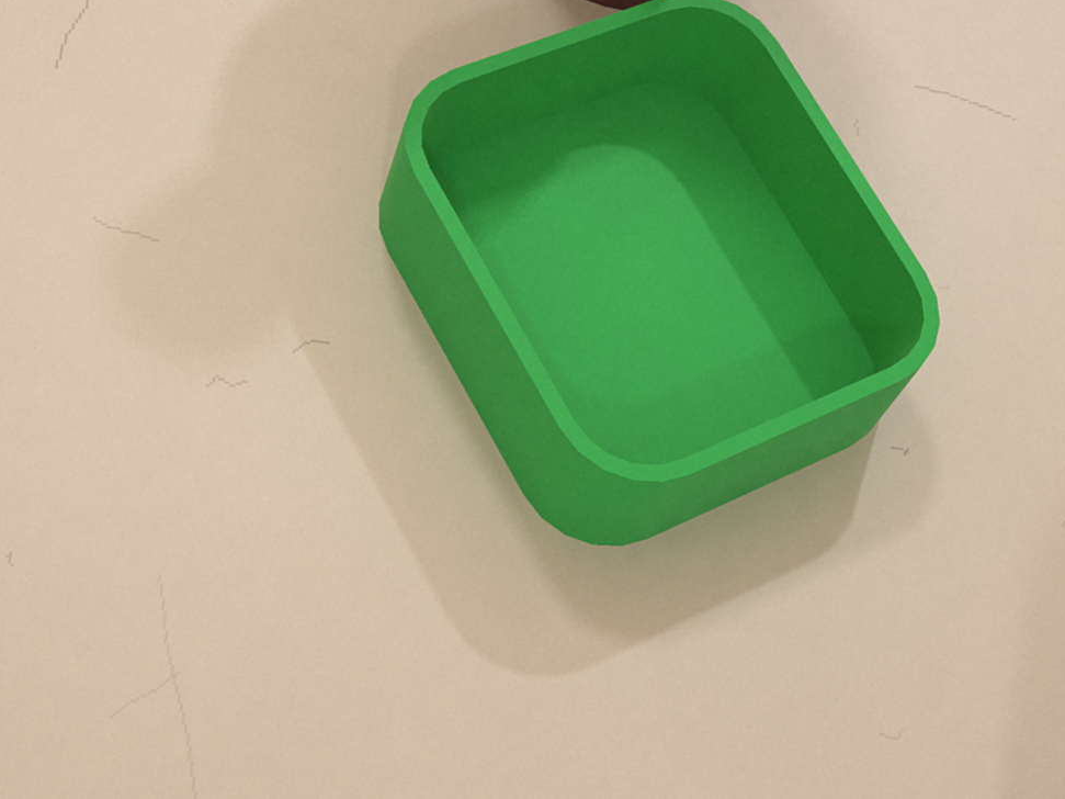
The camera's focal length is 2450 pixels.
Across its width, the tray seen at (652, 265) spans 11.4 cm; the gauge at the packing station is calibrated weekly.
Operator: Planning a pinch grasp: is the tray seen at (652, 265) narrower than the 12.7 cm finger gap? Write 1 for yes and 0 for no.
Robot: 1
